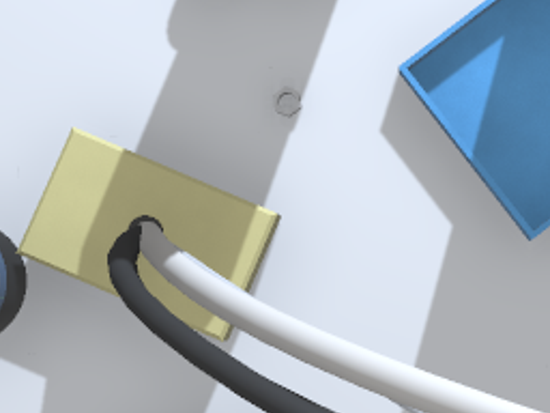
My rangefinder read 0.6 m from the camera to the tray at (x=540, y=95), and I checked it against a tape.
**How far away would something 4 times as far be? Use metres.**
2.4

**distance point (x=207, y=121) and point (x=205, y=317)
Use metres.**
0.077

